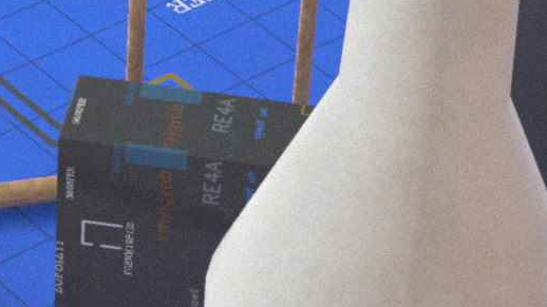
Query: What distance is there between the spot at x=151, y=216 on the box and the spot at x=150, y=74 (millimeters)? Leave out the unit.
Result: 154
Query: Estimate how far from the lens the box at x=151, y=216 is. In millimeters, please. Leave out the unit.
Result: 779
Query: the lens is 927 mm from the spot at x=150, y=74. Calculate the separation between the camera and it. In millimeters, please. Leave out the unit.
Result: 927
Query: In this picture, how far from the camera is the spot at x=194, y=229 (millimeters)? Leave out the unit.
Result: 779
